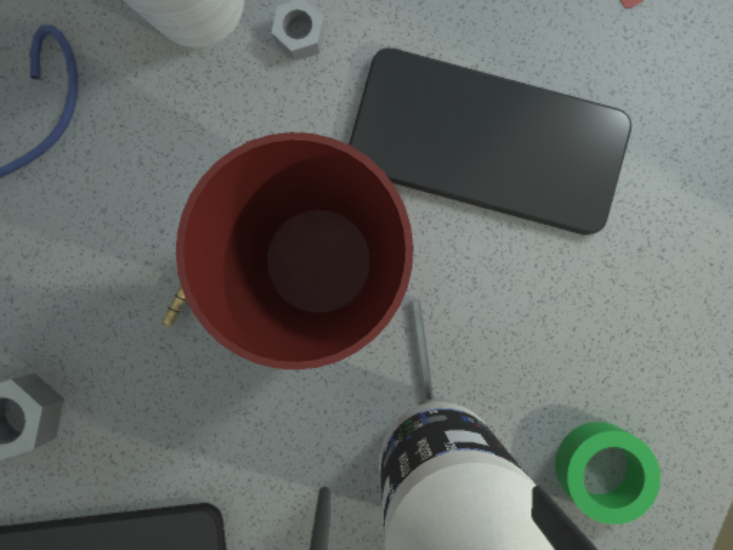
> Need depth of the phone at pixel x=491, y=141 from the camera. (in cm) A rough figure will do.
It's 29 cm away.
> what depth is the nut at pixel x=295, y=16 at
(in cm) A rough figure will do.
30 cm, roughly.
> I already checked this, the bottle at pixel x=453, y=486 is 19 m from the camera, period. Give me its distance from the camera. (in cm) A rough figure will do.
About 19 cm, going by the photo. Is 19 m a typo?
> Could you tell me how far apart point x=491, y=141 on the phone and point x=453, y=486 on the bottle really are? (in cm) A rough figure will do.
About 18 cm, straight-line.
